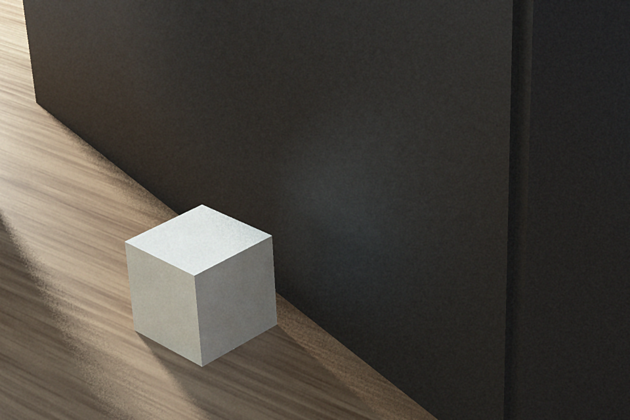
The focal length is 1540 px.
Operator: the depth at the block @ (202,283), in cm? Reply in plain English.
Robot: The depth of the block @ (202,283) is 70.2 centimeters.
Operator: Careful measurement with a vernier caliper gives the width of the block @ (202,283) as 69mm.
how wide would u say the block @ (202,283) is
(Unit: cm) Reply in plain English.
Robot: For the block @ (202,283), the width is 6.9 centimeters.
